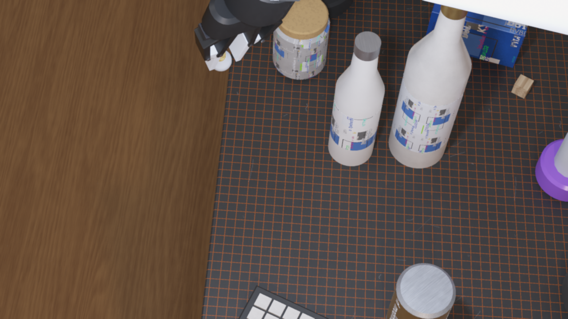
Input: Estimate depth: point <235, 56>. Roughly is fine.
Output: 44in.
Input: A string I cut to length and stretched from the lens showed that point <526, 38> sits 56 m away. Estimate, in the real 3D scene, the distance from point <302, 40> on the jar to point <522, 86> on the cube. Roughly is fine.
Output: 12in.
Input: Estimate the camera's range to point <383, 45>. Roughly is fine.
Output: 55in.
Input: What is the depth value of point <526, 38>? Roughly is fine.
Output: 56 m can't be right. It looks like about 56in.
